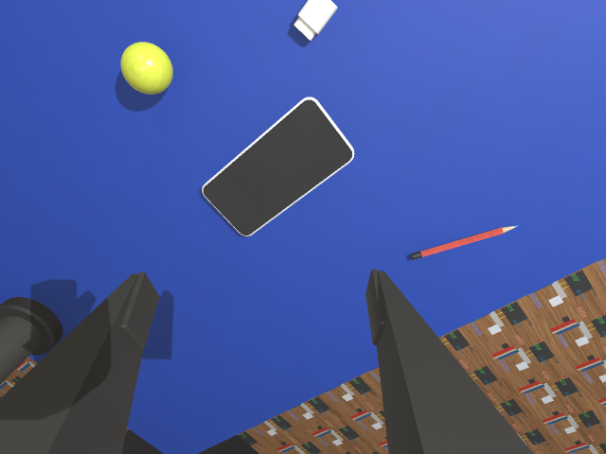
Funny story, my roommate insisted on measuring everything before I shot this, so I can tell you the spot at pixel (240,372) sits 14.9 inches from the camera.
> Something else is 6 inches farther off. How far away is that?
20.9 inches
